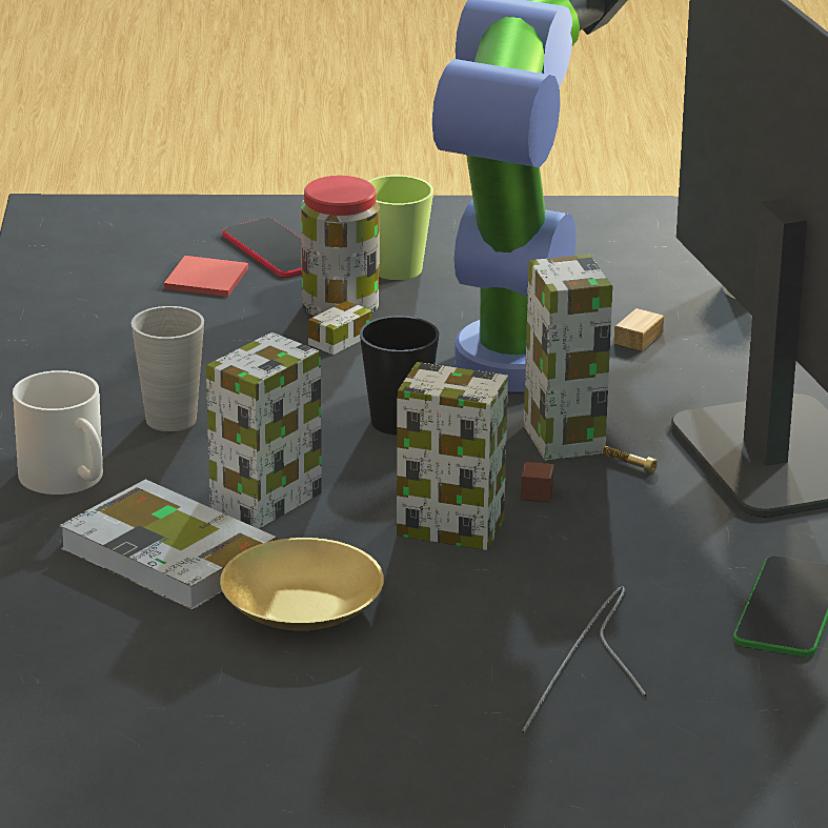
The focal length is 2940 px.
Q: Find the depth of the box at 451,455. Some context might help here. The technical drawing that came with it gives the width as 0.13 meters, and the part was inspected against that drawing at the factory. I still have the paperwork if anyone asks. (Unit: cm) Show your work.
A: Real span = 13.0 cm (given)
Edges: (397, 454), (505, 457)
Span in pixels = √((505 − 397)² + (457 − 454)²) = 108 px
Distance from the camera = focal length × real span / span in pixels = 2940 × 13.0 / 108 = 353.9 cm
